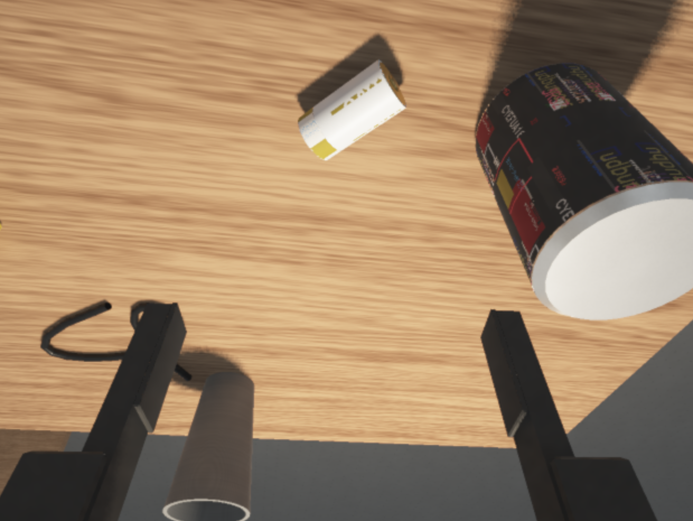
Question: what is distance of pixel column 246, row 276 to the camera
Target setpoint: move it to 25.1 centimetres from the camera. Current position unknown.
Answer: Approximately 33.1 centimetres

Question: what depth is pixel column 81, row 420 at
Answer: Approximately 48.3 centimetres

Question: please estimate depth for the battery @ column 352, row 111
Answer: Approximately 21.6 centimetres

